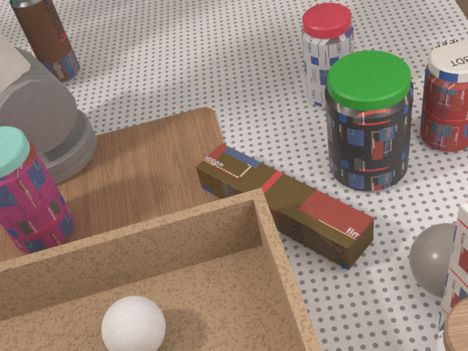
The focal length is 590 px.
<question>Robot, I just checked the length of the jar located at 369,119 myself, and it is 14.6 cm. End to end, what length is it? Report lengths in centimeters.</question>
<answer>14.6</answer>
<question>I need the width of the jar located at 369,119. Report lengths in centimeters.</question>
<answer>8.3</answer>
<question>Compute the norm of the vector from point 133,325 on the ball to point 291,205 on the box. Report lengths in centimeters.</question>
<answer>19.4</answer>
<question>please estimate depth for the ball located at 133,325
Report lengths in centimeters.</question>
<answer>50.2</answer>
